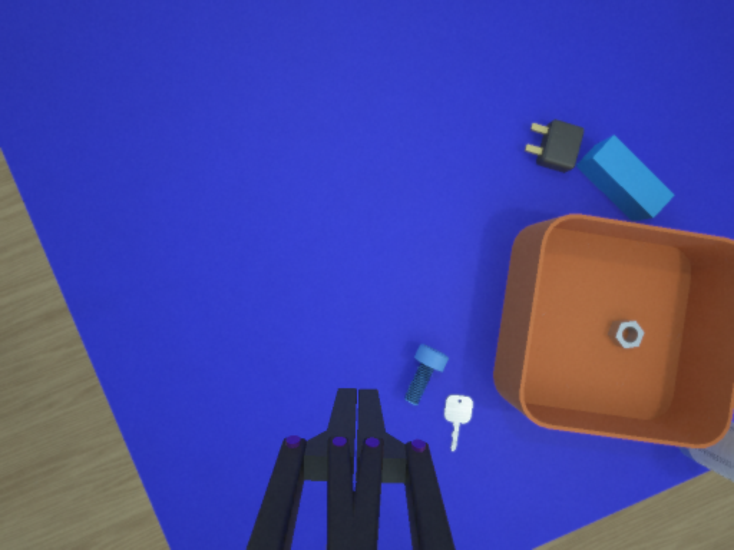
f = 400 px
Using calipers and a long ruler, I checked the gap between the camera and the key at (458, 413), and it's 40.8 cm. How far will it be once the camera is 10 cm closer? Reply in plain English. It works out to 30.8 cm.
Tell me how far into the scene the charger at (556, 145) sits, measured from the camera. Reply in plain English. 39.5 cm.
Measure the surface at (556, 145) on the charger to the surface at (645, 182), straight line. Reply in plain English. Straight line: 9.2 cm.
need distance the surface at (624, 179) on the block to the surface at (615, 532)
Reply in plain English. Straight line: 136.1 cm.
